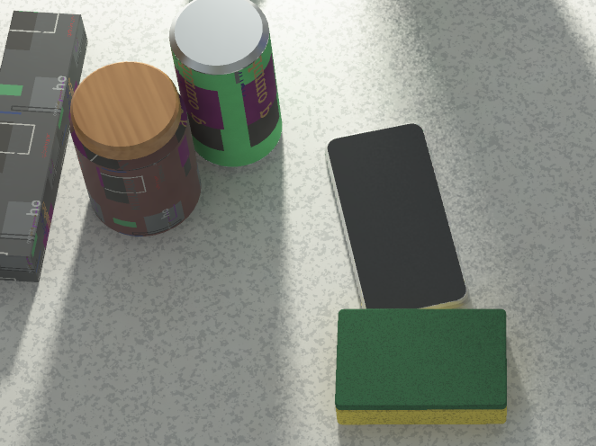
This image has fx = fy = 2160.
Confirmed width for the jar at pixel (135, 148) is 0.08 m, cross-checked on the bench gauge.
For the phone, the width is 0.08 m.
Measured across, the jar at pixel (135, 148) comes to 0.08 m.
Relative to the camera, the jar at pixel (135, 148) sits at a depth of 1.49 m.
